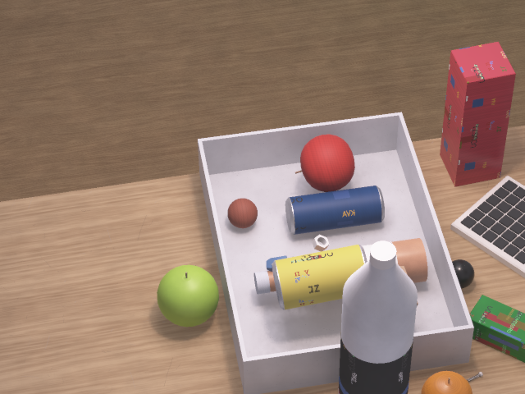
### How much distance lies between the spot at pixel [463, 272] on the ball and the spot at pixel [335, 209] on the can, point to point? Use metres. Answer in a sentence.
The distance is about 0.2 m.

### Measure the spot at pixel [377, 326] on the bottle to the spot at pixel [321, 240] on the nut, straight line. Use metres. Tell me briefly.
About 0.34 m, straight-line.

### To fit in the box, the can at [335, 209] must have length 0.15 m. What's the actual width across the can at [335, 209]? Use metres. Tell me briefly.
Around 0.05 m across.

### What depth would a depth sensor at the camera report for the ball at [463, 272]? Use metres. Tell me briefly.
2.11 m from the camera.

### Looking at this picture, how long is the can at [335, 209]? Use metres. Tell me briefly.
close to 0.14 m

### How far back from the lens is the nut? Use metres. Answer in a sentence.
It's roughly 2.13 m from the lens.

